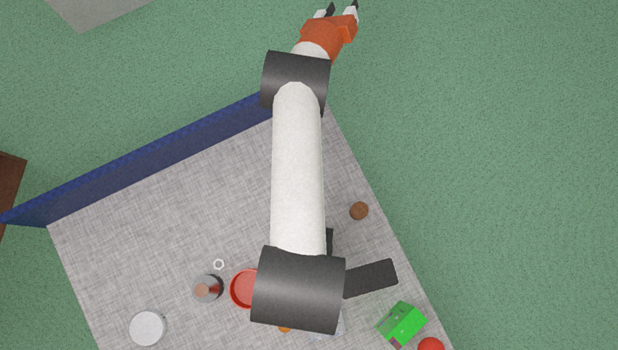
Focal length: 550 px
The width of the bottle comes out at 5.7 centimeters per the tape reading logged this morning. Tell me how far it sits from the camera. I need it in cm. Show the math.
Real size ≈ 5.7 cm (from the question)
Opposite edges: (204, 275), (212, 300)
Size in pixels = √((212 − 204)² + (300 − 275)²) = 26 px
Depth = focal length × real size ÷ size in pixels = 550 × 5.7 ÷ 26 = 120.6 cm
